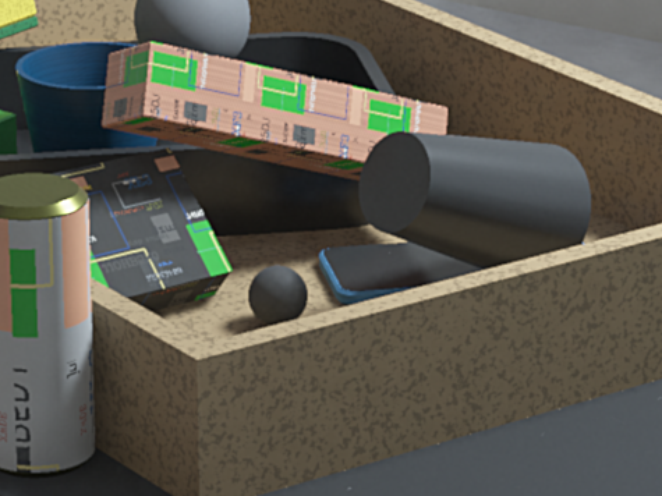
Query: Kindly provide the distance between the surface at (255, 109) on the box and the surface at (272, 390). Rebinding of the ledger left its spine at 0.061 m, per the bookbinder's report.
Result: About 0.27 m apart.
